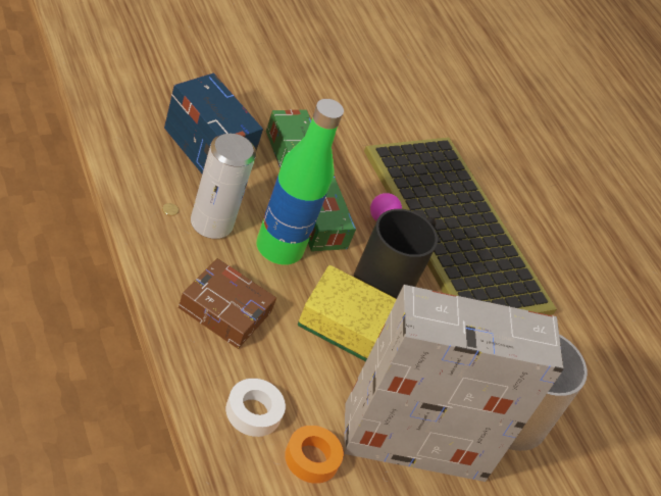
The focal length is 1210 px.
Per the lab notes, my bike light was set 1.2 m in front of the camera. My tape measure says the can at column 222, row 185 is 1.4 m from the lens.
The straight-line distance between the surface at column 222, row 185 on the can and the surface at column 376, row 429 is 0.33 m.
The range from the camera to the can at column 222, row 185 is 1.4 m.
